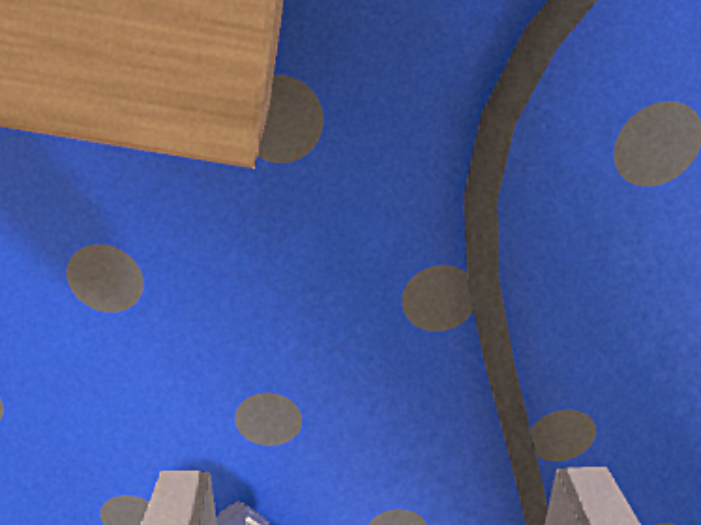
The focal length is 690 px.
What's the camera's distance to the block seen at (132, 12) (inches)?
The block seen at (132, 12) sits about 3.5 inches away.
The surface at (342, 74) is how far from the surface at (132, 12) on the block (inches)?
About 1.9 inches, straight-line.
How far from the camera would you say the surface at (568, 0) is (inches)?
Maybe 4.8 inches.
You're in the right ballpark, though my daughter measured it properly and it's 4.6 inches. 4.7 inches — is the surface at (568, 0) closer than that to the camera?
yes
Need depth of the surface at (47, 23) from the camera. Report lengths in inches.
3.4 inches.
